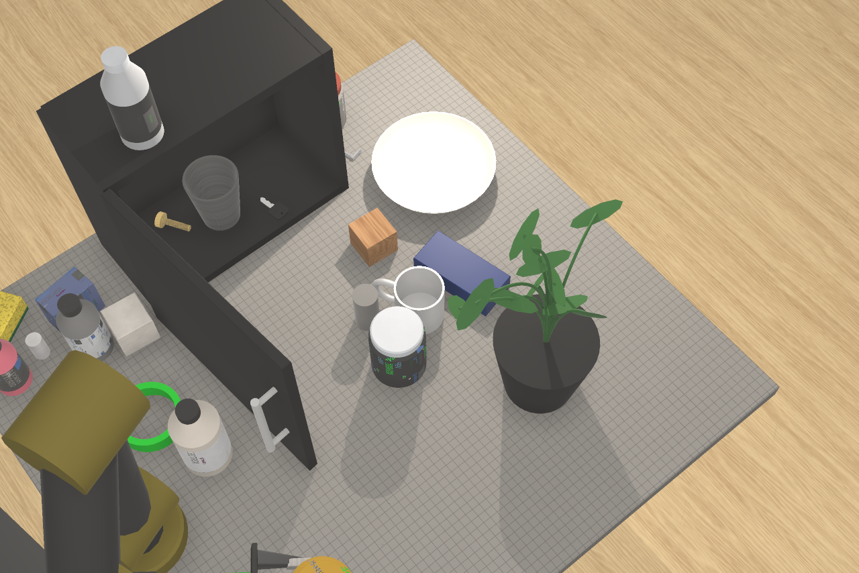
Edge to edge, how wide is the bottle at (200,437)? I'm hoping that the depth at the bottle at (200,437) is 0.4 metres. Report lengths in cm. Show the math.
Depth ≈ 142.8 cm
Endpoints: (177, 448), (223, 424)
Apparent size = √((223 - 177)² + (448 - 424)²) = 52 px
Focal length ≈ 1120 px
True size = depth · apparent size / focal length = 142.8 · 52 / 1120 = 6.6 cm
